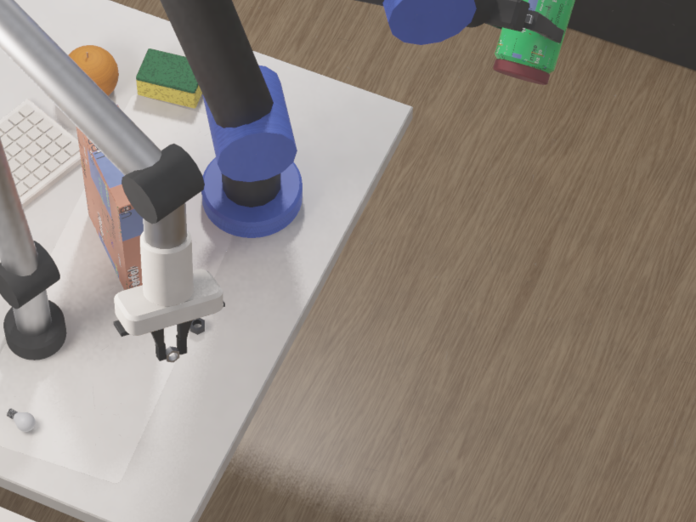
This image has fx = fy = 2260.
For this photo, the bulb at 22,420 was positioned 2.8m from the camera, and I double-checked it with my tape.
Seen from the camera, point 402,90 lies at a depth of 3.9m.
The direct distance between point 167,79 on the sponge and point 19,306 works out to 0.5m.
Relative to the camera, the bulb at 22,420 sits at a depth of 2.8m.
